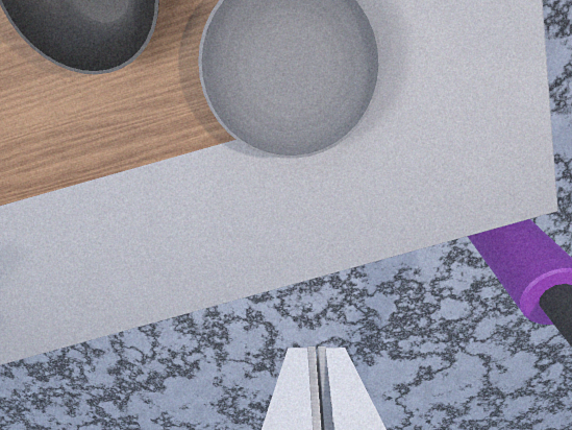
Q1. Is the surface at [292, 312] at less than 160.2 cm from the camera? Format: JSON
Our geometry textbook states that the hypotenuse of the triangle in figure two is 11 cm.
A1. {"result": true}

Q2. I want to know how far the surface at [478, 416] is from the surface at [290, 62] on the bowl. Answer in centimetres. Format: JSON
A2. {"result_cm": 174.6}

